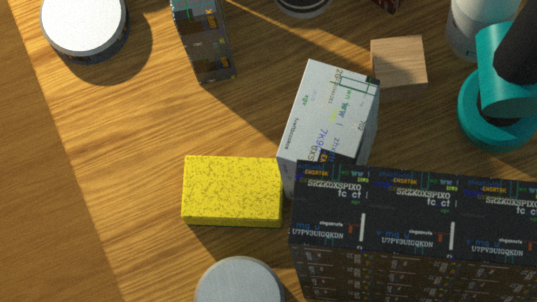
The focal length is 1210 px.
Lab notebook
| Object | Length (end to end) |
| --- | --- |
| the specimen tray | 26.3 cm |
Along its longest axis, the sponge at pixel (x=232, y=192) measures 9.5 cm.
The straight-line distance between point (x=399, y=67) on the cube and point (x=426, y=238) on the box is 32.2 cm.
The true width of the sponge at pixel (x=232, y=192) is 6.6 cm.
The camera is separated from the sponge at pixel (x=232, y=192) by 113.7 cm.
